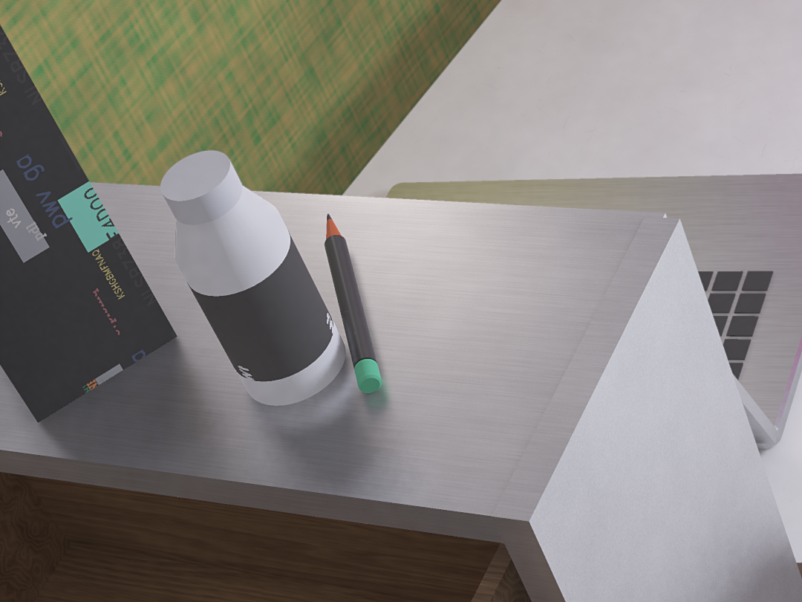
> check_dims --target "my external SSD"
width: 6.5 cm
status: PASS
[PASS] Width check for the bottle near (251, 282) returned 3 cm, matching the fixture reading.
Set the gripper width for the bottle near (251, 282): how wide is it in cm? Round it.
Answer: 3
